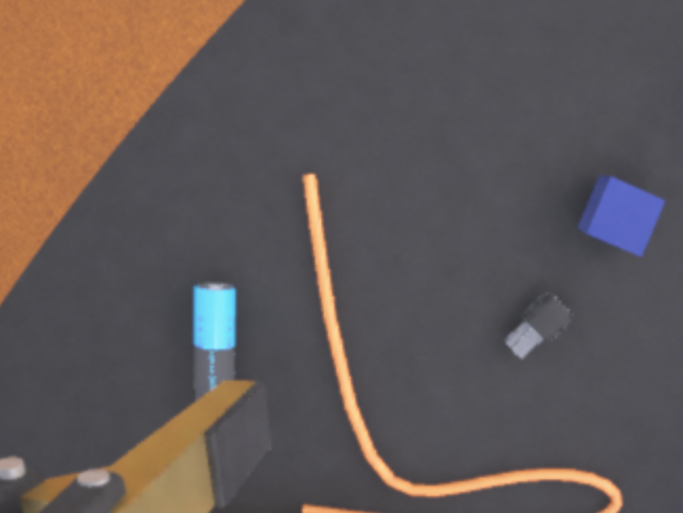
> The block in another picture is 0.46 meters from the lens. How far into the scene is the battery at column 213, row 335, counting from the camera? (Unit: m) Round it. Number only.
0.35
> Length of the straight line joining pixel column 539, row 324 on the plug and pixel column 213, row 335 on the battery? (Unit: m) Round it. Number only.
0.16
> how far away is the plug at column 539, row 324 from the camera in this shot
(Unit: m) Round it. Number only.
0.33
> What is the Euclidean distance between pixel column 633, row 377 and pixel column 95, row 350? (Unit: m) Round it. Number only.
0.29
